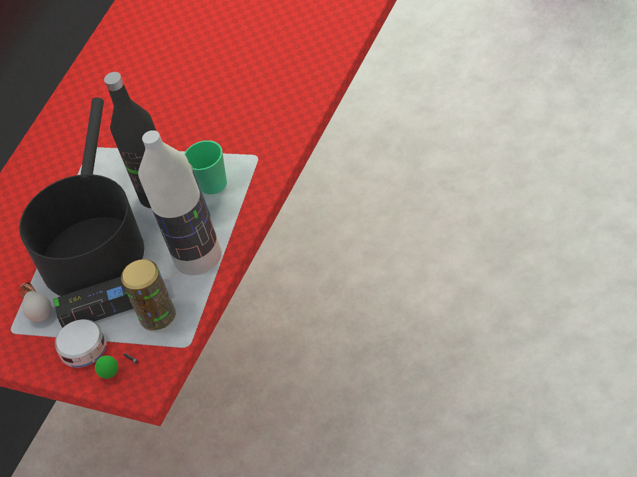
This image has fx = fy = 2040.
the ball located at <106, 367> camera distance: 3.46 m
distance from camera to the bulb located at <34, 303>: 3.57 m
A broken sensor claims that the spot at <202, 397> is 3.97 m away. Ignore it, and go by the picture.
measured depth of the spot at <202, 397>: 4.34 m
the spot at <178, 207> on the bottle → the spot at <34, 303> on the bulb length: 0.33 m
